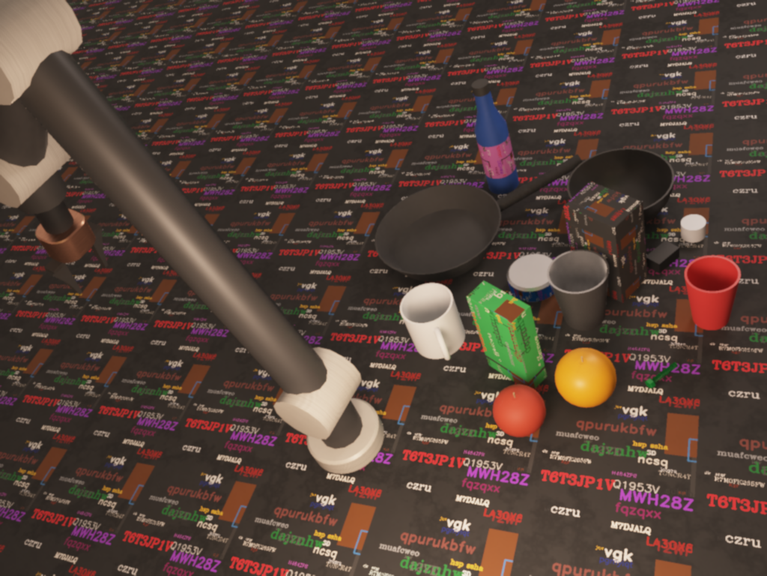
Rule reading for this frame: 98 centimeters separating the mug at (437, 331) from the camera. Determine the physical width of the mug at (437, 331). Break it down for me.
Distance = 98.0 cm (from the question)
Endpoints: (409, 331), (458, 313)
Span in the image = √((458 − 409)² + (331 − 313)²) = 52 px
Focal length ≈ 700 px
Physical span = distance × span in the image ÷ focal length = 98.0 × 52 ÷ 700 = 7.3 cm
